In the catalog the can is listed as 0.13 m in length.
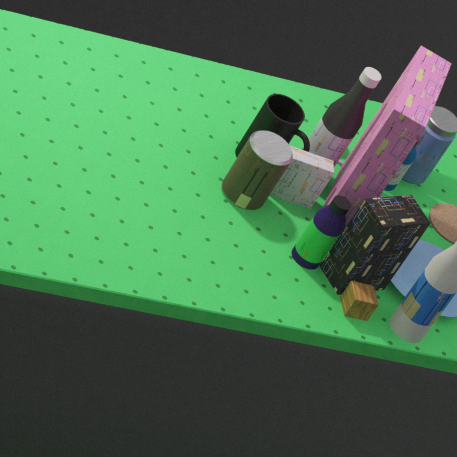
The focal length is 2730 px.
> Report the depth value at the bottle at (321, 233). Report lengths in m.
~4.24 m.
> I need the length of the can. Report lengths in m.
0.13 m.
